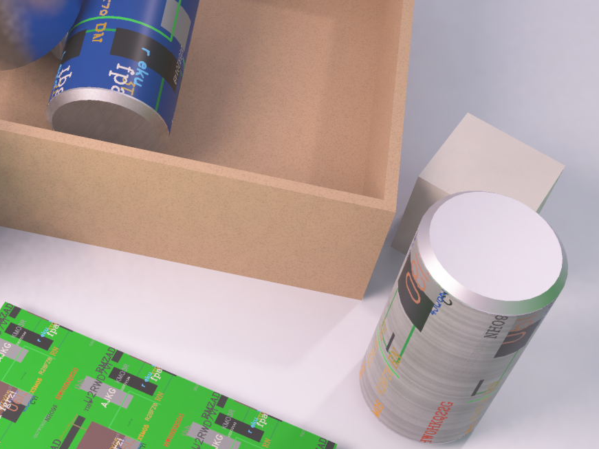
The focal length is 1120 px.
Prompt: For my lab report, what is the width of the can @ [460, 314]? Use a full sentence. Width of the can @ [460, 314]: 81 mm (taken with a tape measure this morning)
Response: Measured across, the can @ [460, 314] comes to 81 mm.

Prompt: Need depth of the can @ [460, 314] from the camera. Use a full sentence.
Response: Seen from the camera, the can @ [460, 314] lies at a depth of 589 mm.

